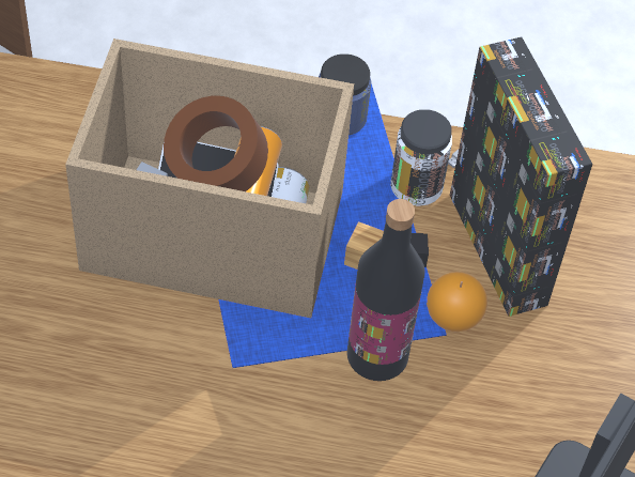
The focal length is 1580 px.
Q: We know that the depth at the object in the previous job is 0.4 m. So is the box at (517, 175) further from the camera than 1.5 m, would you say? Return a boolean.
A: True
